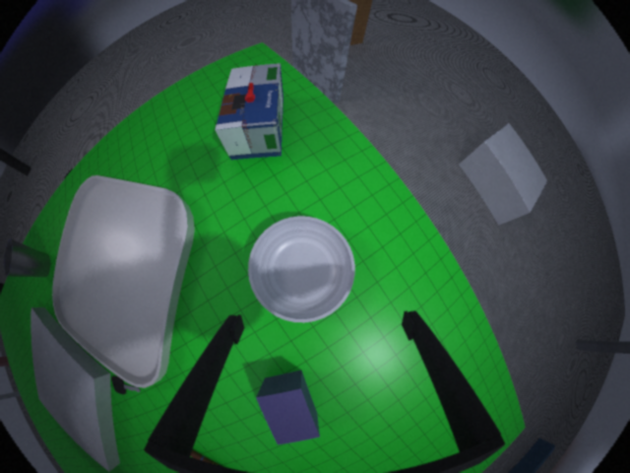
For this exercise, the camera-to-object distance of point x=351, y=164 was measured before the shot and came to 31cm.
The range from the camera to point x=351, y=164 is 31cm.
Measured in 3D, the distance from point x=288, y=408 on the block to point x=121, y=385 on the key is 30cm.
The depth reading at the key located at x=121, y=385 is 21cm.
